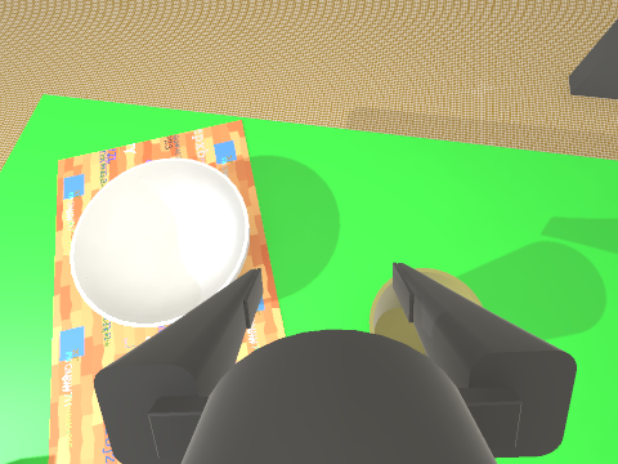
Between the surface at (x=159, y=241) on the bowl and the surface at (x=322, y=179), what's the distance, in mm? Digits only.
191
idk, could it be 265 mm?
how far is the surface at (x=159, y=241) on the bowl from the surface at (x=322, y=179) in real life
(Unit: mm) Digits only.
191
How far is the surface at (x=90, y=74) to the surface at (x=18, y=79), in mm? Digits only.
274
